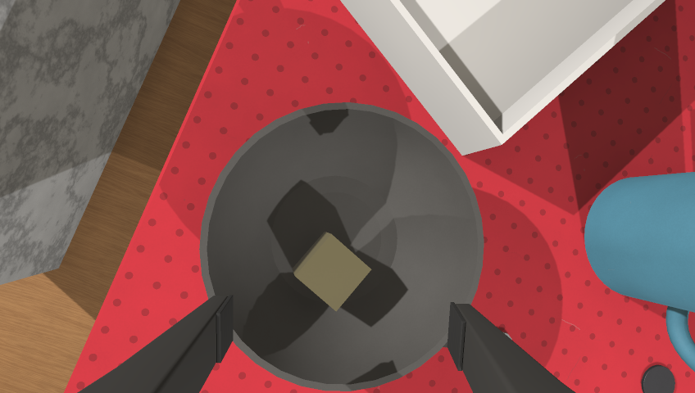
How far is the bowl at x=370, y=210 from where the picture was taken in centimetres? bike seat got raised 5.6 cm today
24.2

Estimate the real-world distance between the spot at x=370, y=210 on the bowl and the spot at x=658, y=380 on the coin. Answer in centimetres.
20.7

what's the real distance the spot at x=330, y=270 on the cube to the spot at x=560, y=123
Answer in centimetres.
16.6

